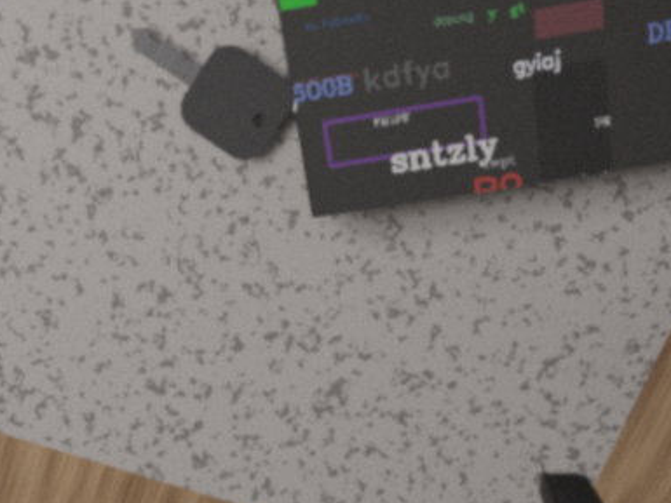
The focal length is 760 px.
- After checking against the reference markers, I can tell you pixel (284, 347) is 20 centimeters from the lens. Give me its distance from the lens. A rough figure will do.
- 20 centimeters
